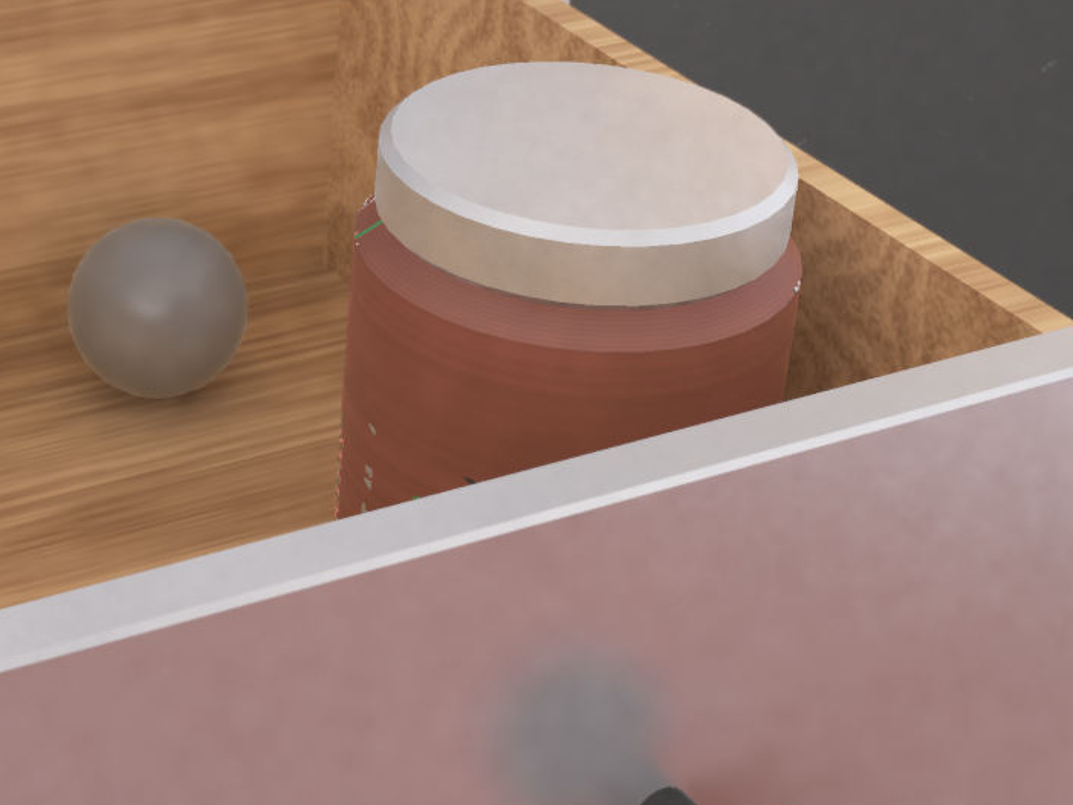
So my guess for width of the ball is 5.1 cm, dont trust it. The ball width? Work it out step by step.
Distance from the camera ≈ 63.9 cm
Edge pixels: (94, 244), (221, 370)
Size in the image = sqrt((221 - 94)^2 + (370 - 244)^2) = 179 px
Focal length ≈ 2940 px
Real size = distance from the camera * size in the image / focal length = 63.9 * 179 / 2940 = 3.9 cm
